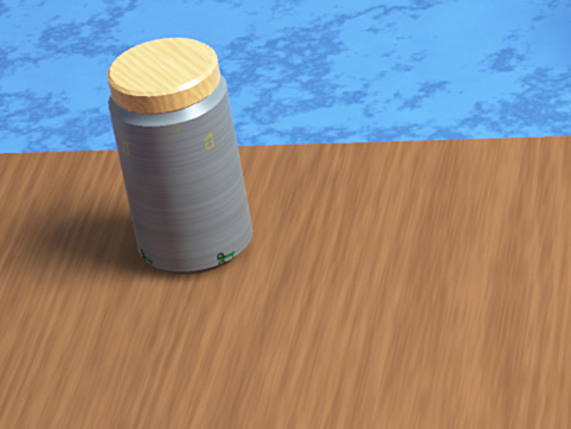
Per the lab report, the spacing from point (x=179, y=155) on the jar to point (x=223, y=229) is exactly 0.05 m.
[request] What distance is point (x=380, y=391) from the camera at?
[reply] 1.16 m from the camera.
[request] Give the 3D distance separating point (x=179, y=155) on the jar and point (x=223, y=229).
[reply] I get 0.05 m.
